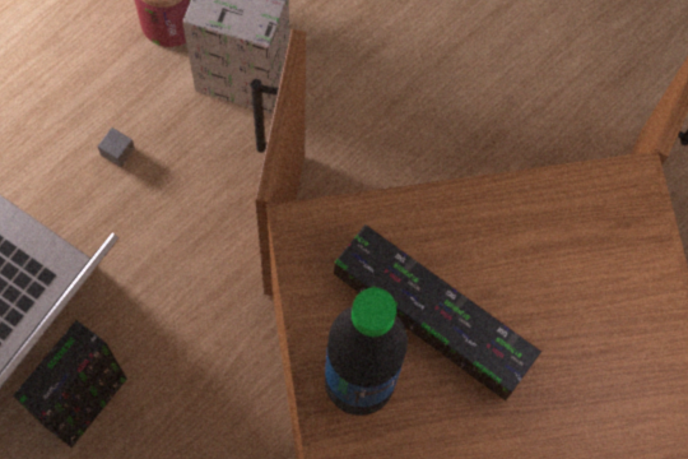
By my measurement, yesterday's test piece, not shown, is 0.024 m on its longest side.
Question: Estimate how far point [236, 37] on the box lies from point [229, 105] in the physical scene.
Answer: 0.175 m

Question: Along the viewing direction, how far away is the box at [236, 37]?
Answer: 1.369 m

